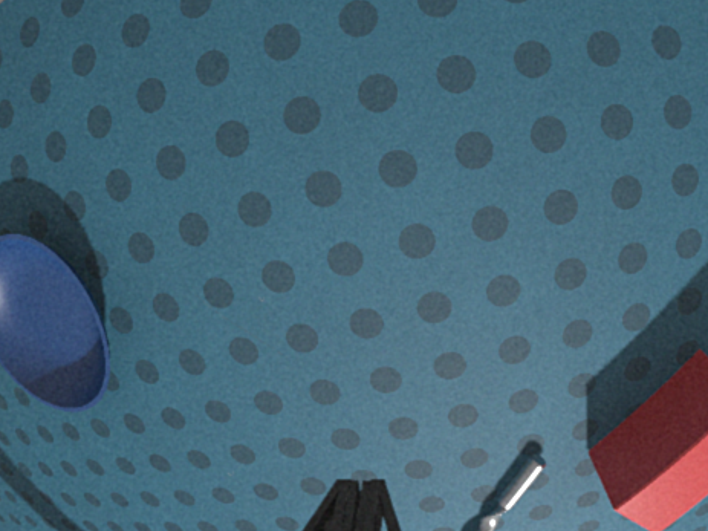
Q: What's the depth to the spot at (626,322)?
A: ~8.3 inches
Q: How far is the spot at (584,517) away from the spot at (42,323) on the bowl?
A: ~15.2 inches
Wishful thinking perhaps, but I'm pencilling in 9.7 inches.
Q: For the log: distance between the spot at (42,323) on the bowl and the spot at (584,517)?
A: ~15.2 inches
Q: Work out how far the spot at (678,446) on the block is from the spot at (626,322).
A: ~2.9 inches
